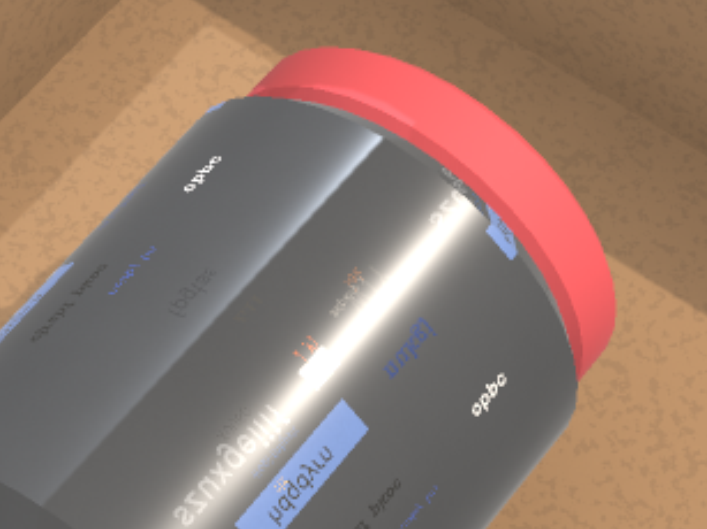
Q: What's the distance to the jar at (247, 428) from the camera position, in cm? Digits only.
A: 44.2
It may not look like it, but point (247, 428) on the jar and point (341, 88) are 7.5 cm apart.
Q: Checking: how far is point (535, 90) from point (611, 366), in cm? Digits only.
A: 7
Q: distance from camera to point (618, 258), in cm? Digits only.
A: 57.9
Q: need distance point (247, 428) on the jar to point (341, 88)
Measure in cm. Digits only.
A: 7.5
